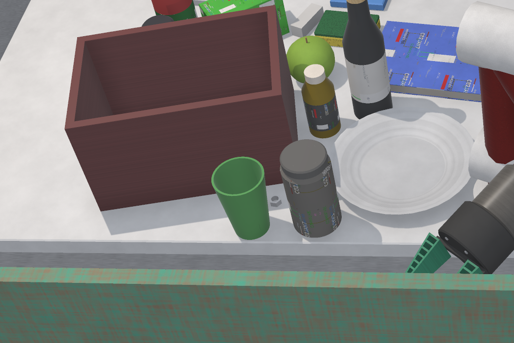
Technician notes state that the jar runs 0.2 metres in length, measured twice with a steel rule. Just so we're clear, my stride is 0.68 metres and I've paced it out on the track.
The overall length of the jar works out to 0.2 metres.
